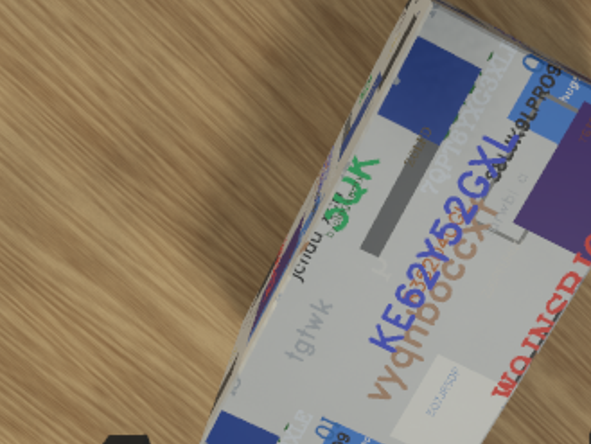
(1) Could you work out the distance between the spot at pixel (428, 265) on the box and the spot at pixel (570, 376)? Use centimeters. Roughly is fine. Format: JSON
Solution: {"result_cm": 12}
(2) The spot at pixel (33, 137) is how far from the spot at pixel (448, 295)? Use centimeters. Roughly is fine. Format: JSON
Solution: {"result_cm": 15}
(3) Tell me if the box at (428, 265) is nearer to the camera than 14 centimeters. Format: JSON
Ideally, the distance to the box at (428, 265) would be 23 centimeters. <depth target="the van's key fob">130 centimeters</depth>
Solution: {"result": false}
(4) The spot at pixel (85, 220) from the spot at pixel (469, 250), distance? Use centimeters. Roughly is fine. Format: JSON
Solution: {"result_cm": 14}
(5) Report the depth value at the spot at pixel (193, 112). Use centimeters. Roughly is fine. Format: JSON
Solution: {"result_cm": 29}
